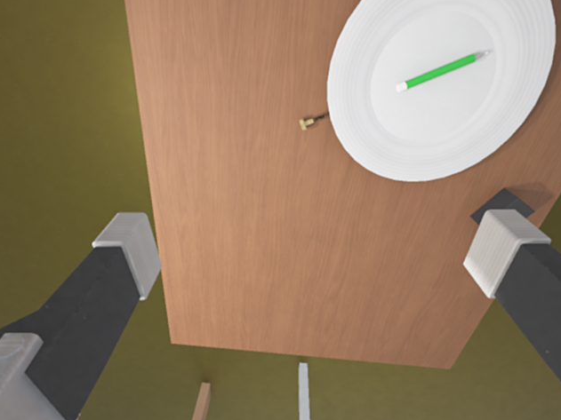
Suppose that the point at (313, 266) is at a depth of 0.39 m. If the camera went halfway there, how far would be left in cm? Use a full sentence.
That comes to 19.5 centimetres.
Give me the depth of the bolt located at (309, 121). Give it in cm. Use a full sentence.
The range from the camera to the bolt located at (309, 121) is 29 centimetres.
